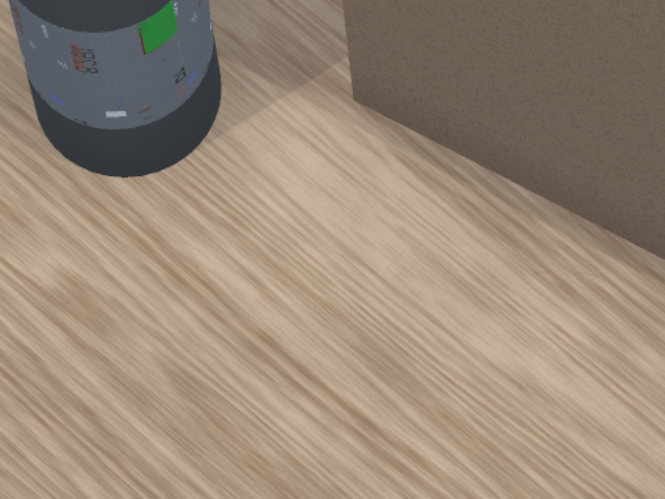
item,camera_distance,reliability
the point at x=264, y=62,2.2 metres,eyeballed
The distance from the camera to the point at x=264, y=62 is 1.82 metres.
